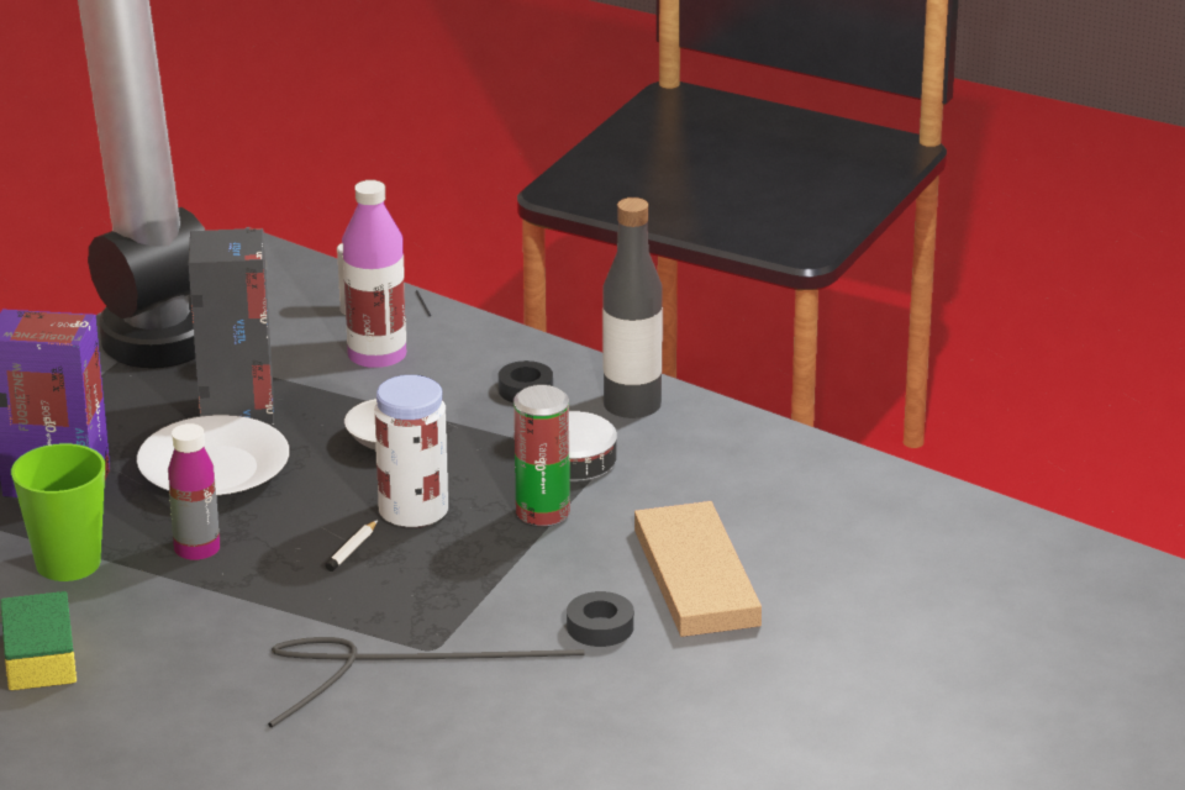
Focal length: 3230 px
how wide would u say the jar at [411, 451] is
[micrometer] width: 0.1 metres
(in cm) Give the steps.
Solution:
True span ≈ 10.0 cm (given)
No estimate is needed, so the answer is 10.0 cm.
